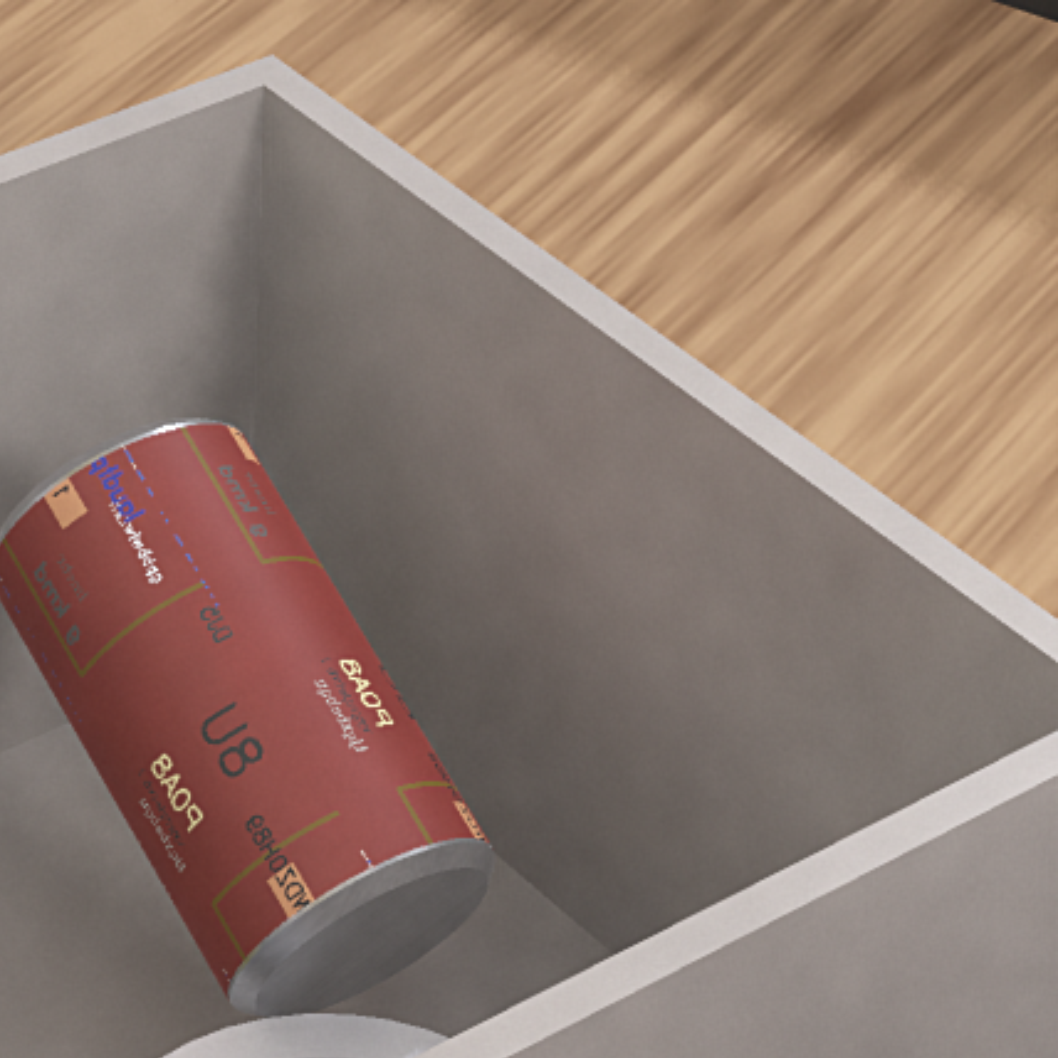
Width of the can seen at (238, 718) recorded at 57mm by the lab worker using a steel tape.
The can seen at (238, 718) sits 887mm from the camera.
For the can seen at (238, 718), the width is 57mm.
